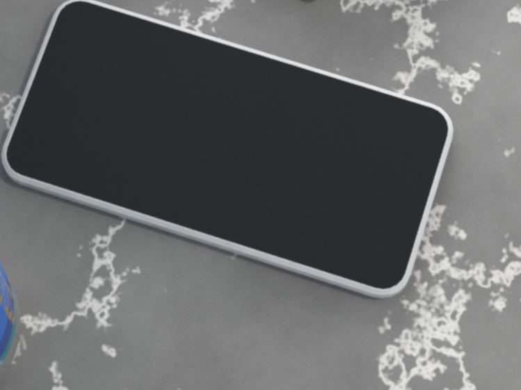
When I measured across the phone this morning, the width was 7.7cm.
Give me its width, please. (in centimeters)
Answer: 7.7cm.
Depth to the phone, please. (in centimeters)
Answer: Approximately 66.9cm.
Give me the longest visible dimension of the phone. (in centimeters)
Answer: Approximately 15.8cm.
